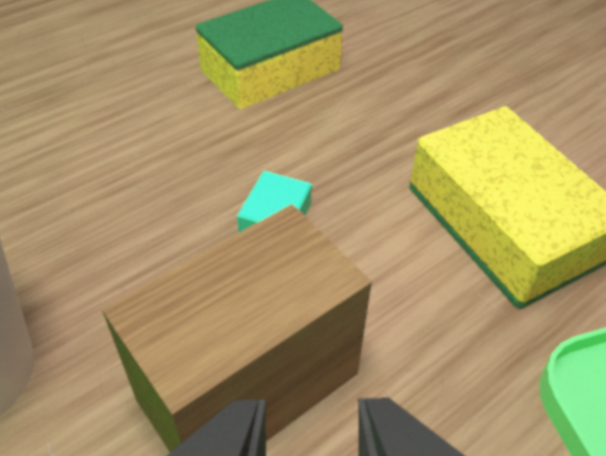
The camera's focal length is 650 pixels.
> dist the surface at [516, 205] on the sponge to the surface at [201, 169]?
~0.19 metres
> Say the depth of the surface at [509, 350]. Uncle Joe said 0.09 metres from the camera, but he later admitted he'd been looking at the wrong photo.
The camera is 0.32 metres from the surface at [509, 350].
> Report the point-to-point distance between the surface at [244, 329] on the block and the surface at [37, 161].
It comes to 0.23 metres.
